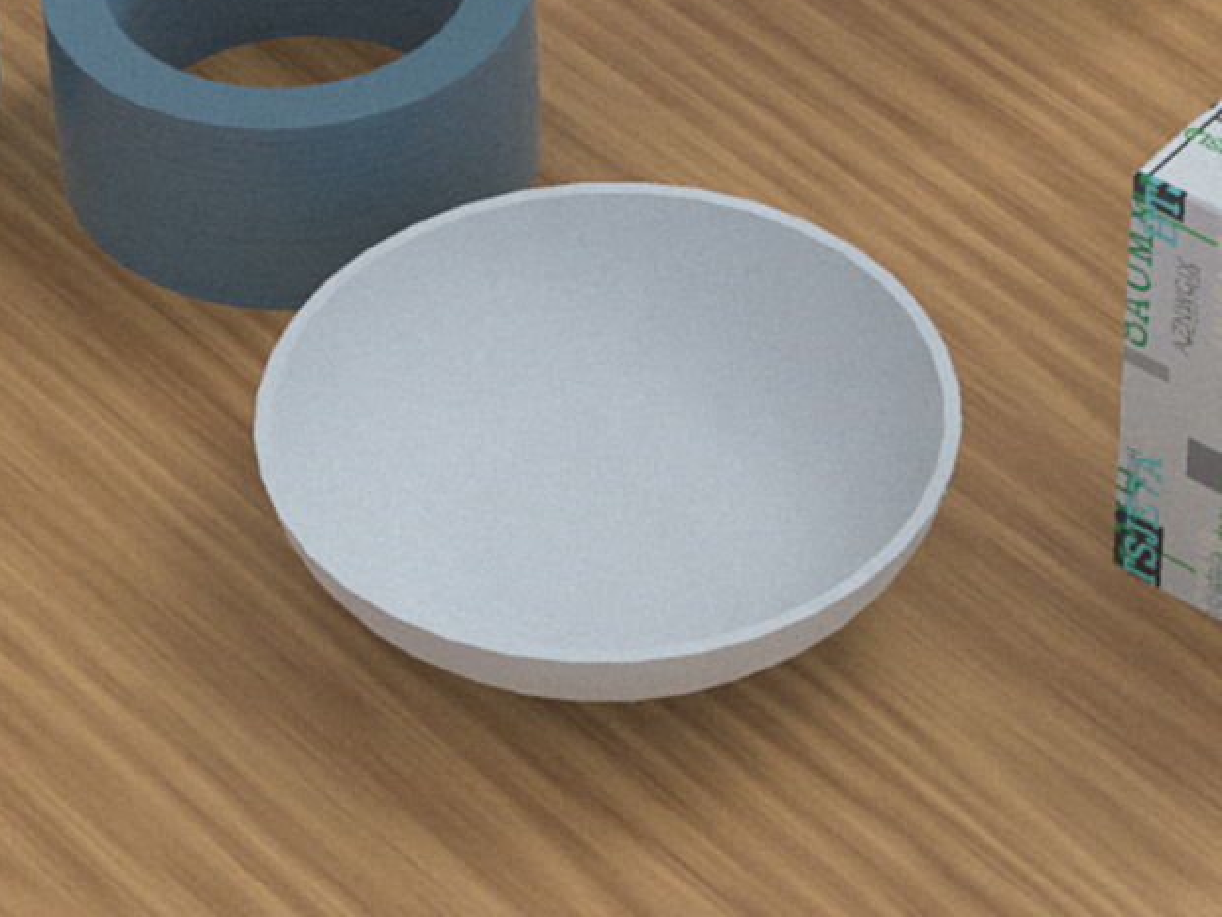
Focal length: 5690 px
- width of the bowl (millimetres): 132
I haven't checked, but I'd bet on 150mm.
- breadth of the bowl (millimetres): 132
